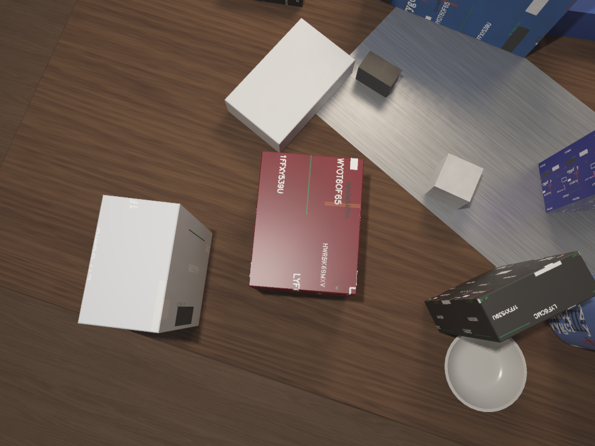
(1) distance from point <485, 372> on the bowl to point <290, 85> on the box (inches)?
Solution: 15.1
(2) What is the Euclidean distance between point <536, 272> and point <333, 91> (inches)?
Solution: 12.1
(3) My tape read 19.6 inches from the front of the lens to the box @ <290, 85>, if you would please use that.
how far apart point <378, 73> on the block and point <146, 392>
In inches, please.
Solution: 38.4
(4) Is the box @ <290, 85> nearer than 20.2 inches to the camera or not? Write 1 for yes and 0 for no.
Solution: 1
